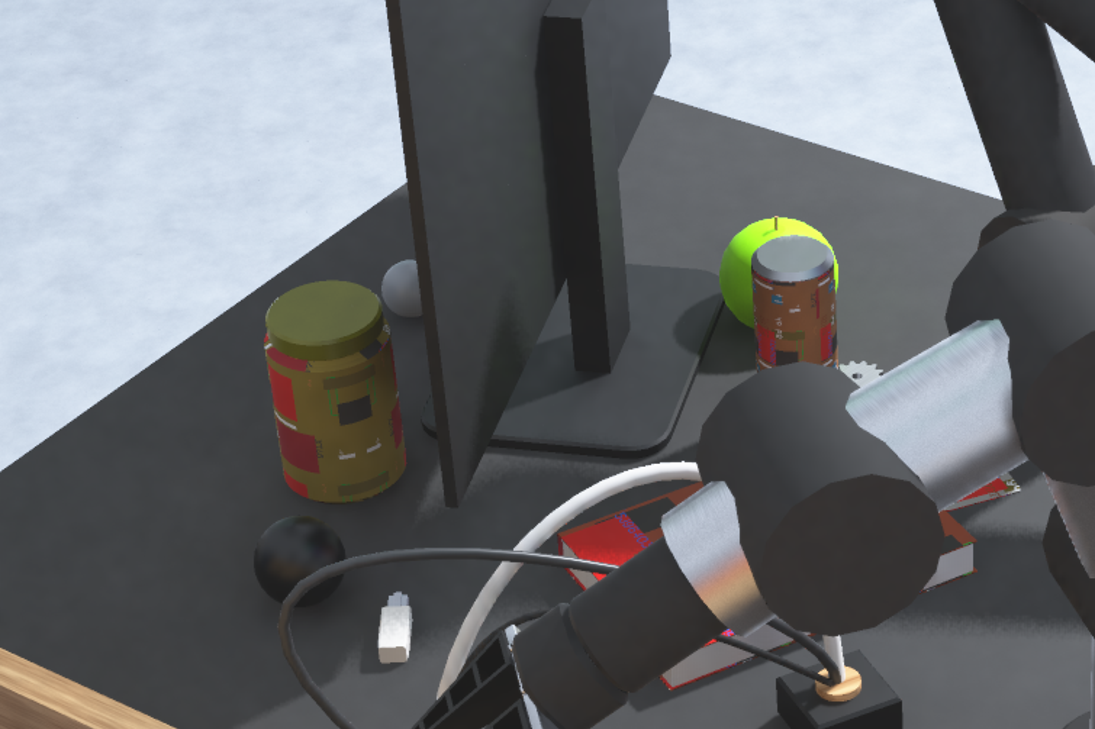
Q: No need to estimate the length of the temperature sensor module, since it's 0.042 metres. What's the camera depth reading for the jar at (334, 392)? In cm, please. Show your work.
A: Actual size ≈ 14.3 cm
Edges: (318, 281), (351, 502)
Size in pixels = √((351 - 318)² + (502 - 281)²) = 223 px
Focal length ≈ 3390 px
Depth = focal length × actual size / size in pixels = 3390 × 14.3 / 223 = 217.4 cm
